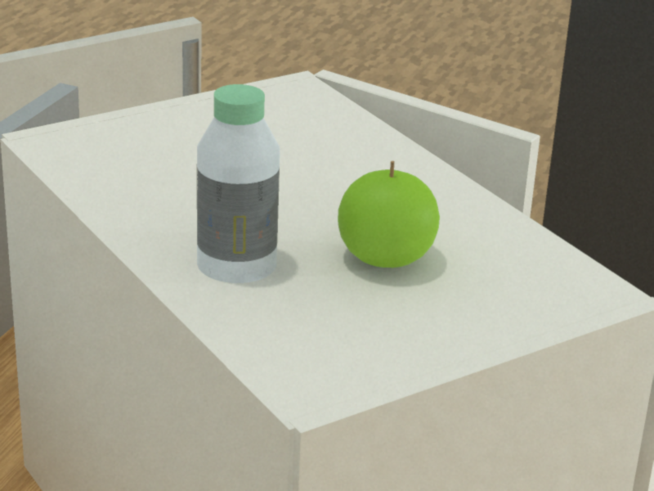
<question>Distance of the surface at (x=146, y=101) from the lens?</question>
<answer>Roughly 2292mm from the viewpoint.</answer>
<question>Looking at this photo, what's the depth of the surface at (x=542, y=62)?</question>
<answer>4453mm, roughly.</answer>
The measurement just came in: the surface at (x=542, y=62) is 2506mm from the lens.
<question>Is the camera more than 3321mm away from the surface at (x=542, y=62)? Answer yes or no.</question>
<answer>no</answer>
